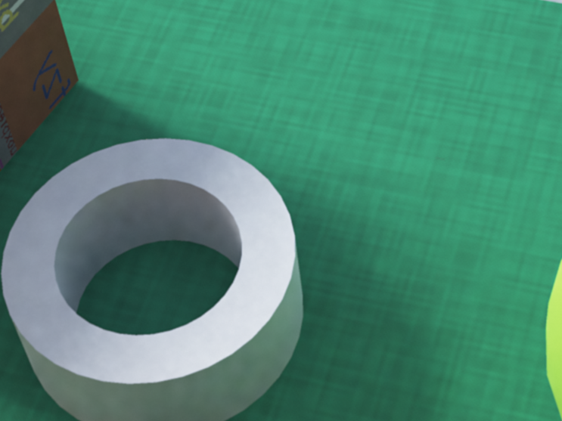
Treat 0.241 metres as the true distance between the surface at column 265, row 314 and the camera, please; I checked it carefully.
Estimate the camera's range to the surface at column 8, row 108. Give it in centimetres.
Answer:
Approx. 27.8 cm
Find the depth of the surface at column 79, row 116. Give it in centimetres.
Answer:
Approx. 29.1 cm
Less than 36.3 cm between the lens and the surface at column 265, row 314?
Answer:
Yes
